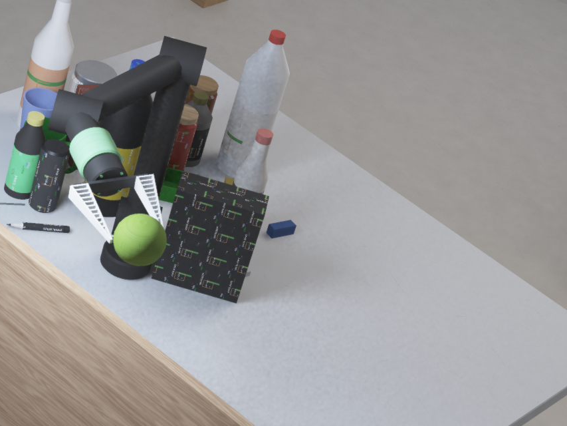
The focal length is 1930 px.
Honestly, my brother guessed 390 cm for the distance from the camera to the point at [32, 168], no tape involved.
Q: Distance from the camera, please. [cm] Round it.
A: about 352 cm
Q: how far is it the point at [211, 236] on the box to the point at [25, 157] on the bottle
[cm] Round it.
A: about 38 cm
